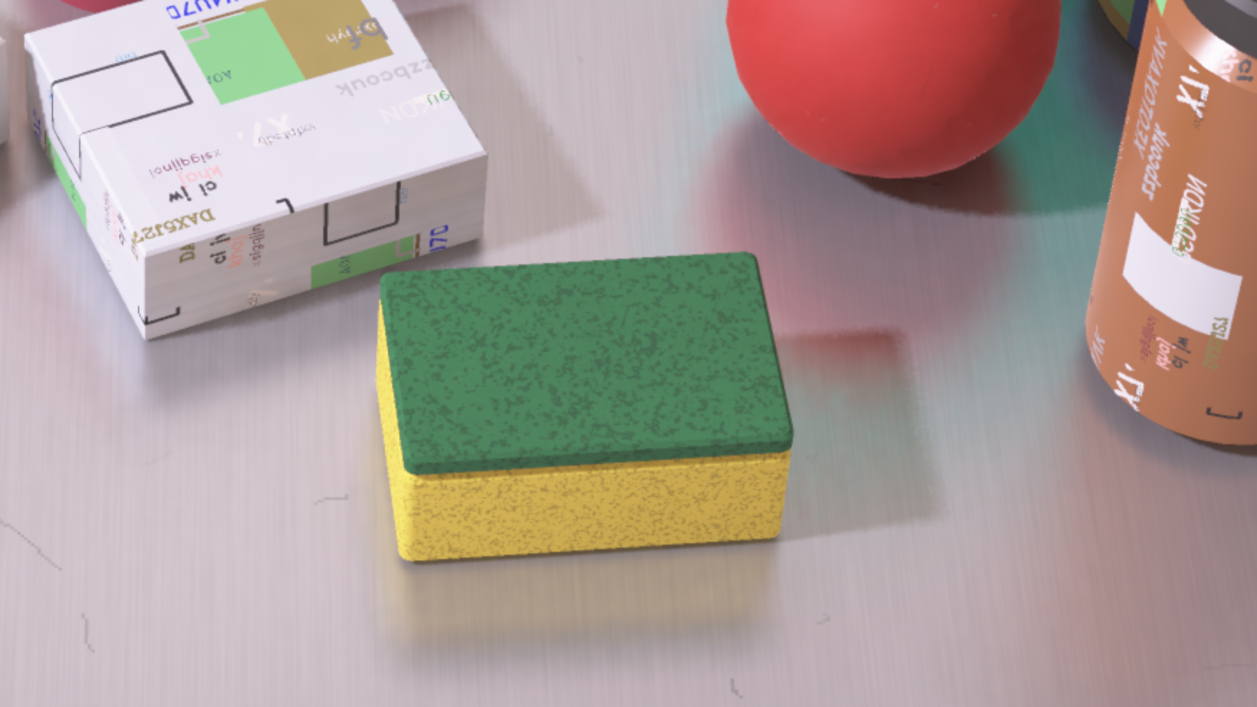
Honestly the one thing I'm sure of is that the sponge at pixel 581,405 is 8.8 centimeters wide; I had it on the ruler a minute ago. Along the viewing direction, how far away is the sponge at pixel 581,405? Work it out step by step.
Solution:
True span ≈ 8.8 cm (given)
Edges: (381, 417), (784, 392)
Apparent span = √((784 − 381)² + (417 − 392)²) = 404 px
Focal length ≈ 4780 px
Depth = focal length × true span ÷ apparent span = 4780 × 8.8 ÷ 404 = 104.1 cm
